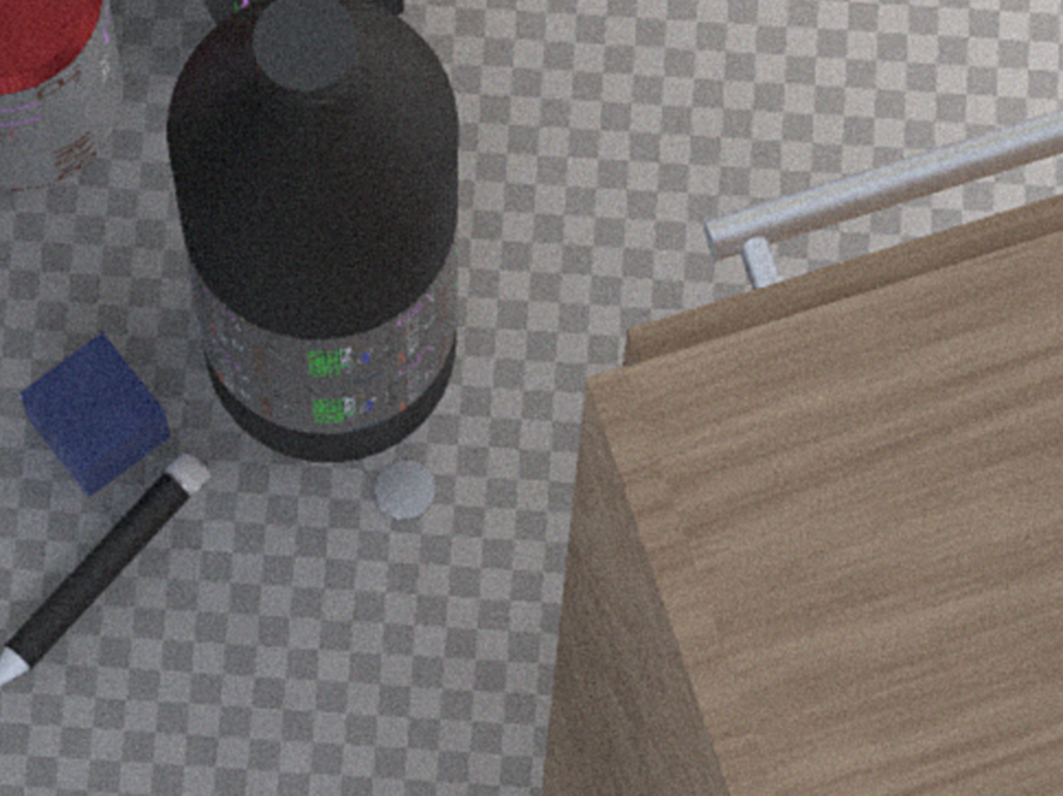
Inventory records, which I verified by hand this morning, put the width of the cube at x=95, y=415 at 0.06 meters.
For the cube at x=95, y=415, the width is 0.06 meters.
